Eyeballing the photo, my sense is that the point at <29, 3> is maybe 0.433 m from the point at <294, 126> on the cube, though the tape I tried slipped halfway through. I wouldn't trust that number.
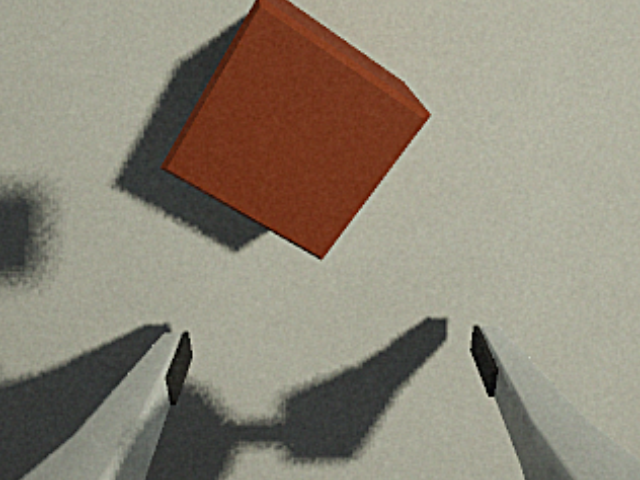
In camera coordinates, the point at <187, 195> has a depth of 0.161 m.
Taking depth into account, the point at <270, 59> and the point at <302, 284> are 0.092 m apart.
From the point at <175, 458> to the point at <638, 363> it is 0.186 m.
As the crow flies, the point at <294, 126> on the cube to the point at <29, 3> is 0.089 m.
